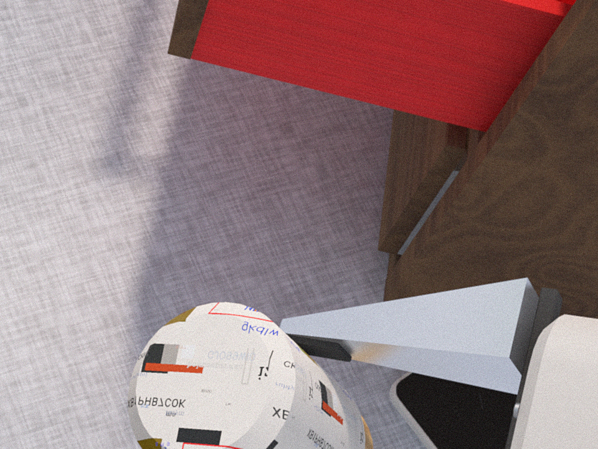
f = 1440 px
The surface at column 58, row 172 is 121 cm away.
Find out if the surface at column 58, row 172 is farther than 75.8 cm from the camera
yes
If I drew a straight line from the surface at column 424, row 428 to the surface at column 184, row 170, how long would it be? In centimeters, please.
I get 30 cm.
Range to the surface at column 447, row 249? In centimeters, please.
Depth: 113.6 cm.
